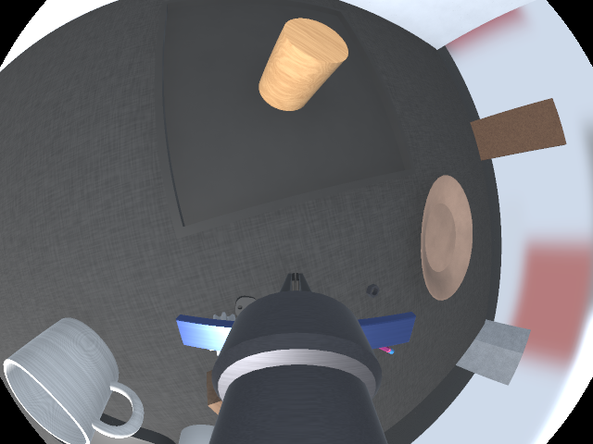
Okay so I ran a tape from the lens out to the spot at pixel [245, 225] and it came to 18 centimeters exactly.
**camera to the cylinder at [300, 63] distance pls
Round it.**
12 centimeters

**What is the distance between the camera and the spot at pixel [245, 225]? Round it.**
18 centimeters

